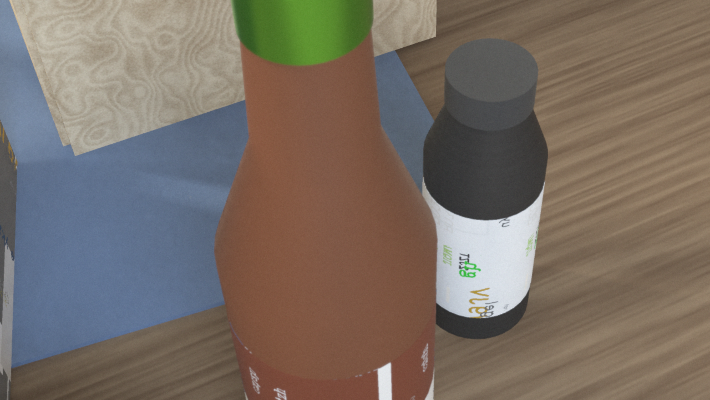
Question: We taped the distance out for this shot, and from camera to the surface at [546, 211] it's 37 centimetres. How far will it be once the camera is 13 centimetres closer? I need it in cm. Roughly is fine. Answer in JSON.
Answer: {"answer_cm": 24}

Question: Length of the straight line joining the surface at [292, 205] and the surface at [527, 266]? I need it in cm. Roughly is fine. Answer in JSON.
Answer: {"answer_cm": 14}

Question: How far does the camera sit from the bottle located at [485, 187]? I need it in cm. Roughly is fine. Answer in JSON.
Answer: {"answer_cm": 29}

